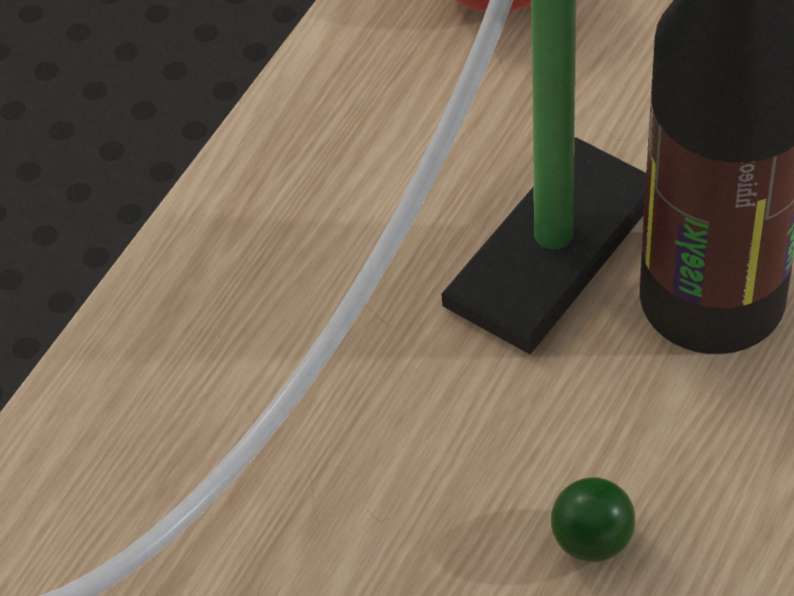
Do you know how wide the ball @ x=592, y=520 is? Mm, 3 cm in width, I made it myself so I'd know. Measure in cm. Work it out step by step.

Real size ~ 3.0 cm (from the question)
There's nothing to calculate: the width is 3.0 cm.
